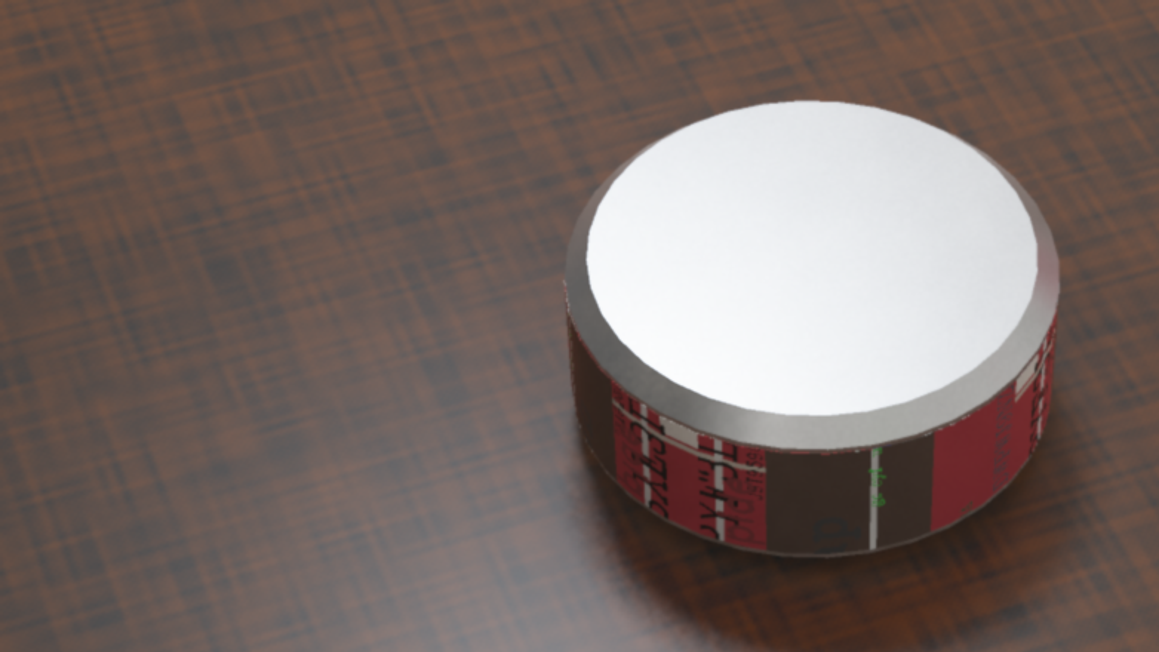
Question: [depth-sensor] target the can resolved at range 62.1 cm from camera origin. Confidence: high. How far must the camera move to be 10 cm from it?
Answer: 52.1 cm

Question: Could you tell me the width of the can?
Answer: around 8.2 cm

